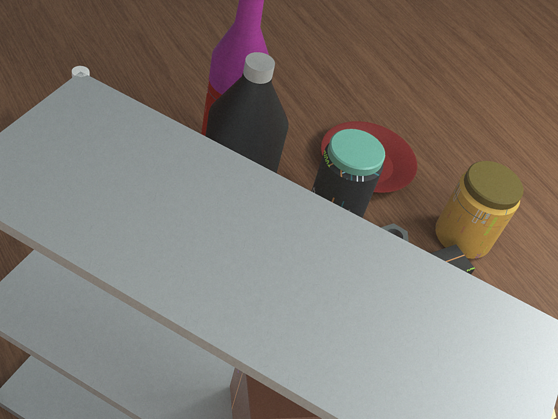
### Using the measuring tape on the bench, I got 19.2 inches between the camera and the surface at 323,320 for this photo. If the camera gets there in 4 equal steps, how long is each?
That would be 4.8 inches.

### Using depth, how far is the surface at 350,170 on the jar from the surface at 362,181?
As the crow flies, the surface at 350,170 on the jar to the surface at 362,181 is 1 inch.

